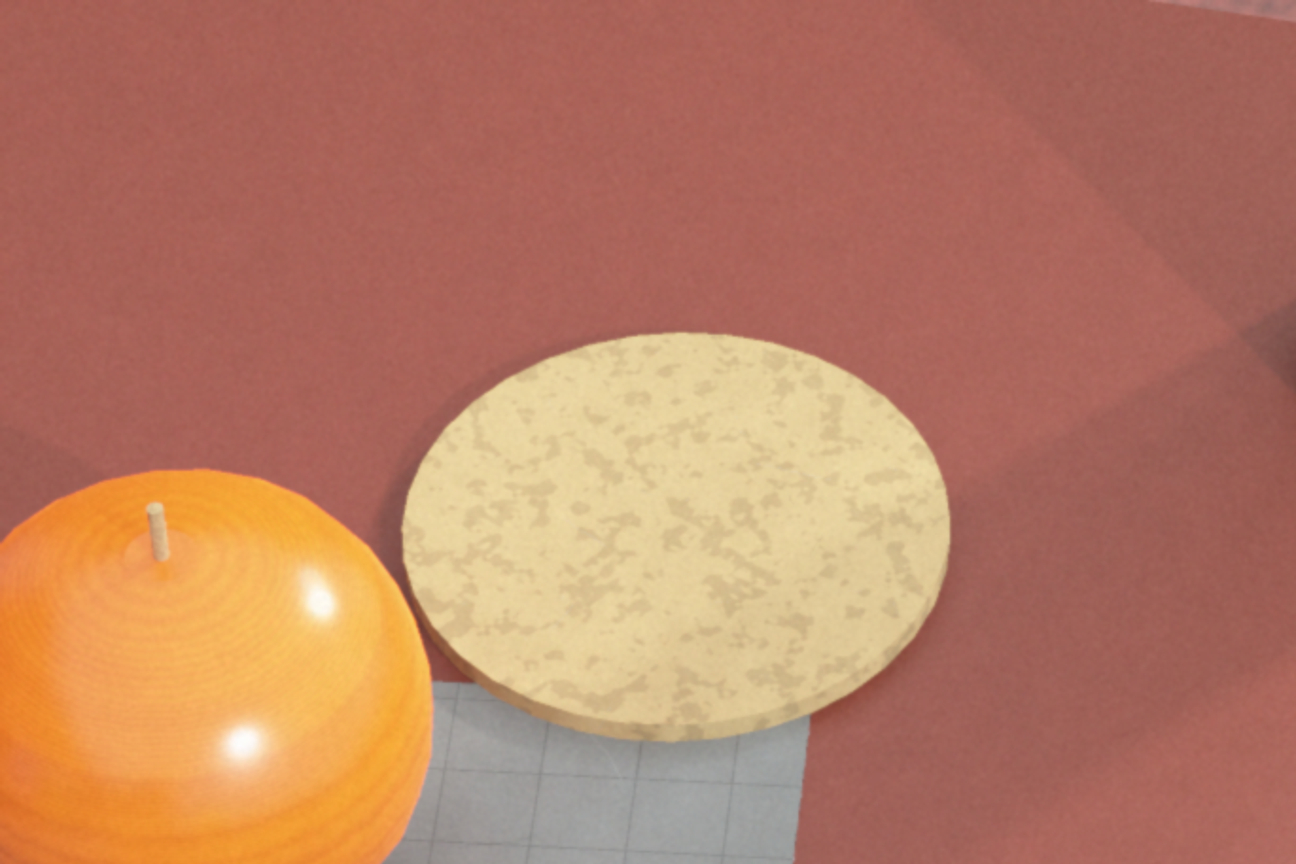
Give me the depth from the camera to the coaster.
112.2 cm.
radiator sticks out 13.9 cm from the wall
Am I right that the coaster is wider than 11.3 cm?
No.
